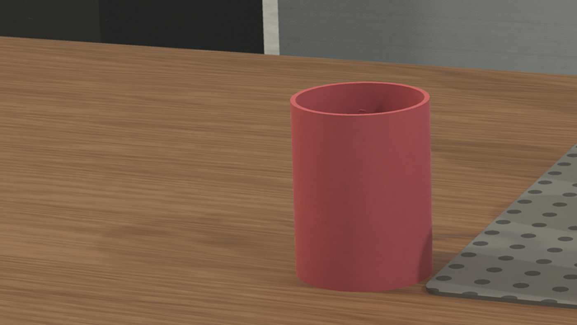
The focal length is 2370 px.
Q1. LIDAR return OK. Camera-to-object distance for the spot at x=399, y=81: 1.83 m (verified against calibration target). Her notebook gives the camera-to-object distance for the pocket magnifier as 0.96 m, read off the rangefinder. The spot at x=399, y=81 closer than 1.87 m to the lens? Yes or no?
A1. Yes

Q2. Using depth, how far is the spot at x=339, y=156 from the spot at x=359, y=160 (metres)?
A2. 0.01

